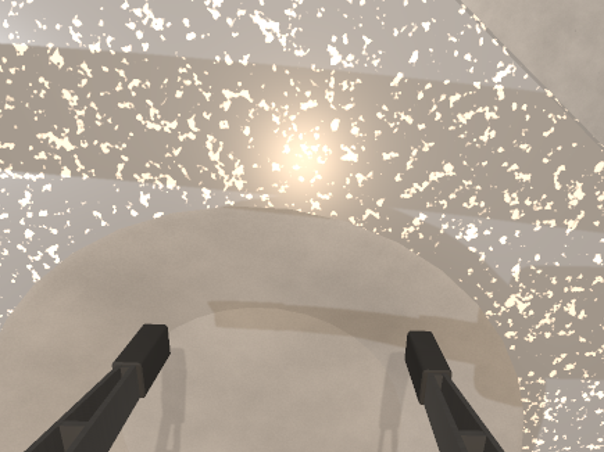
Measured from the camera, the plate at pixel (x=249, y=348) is 18 cm away.
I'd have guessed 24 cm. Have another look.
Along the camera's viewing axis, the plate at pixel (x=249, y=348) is 18 cm out.
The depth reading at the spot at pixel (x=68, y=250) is 17 cm.
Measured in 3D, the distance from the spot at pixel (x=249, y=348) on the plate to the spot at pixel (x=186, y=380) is 4 cm.
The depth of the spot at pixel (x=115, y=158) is 16 cm.
